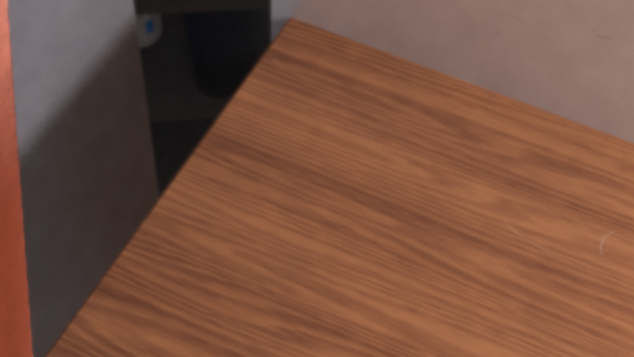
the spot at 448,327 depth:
19.7 in
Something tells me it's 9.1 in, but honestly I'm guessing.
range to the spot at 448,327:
19.7 in
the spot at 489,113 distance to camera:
22.6 in
